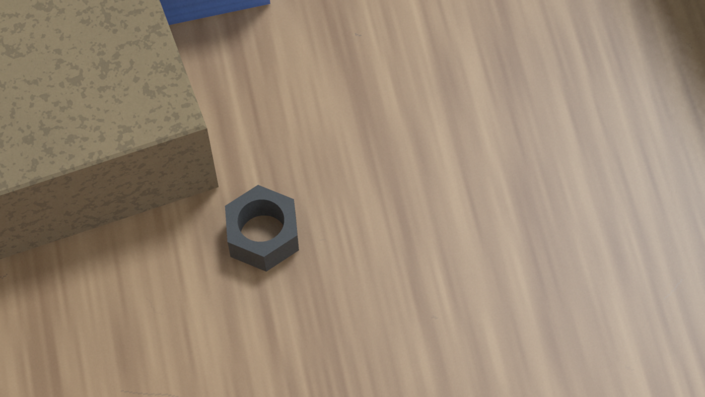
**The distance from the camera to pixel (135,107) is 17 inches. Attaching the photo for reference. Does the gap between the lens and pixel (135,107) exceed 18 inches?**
No

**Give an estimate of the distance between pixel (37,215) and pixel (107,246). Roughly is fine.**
I get 1 inch.

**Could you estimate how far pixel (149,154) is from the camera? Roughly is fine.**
That's 17 inches.

